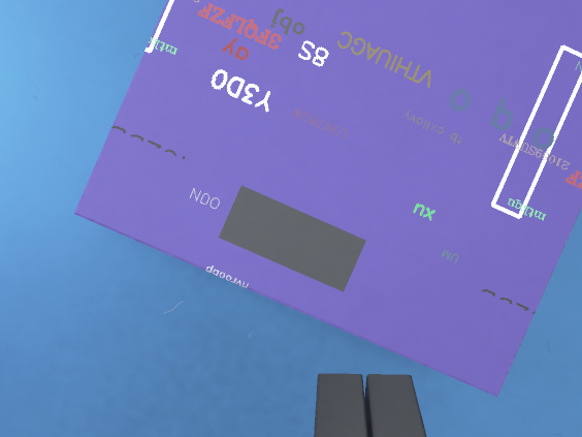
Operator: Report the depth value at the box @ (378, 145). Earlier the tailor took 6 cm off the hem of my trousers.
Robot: 19.6 cm
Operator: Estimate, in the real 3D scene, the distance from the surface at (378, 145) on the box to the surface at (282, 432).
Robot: 11.3 cm
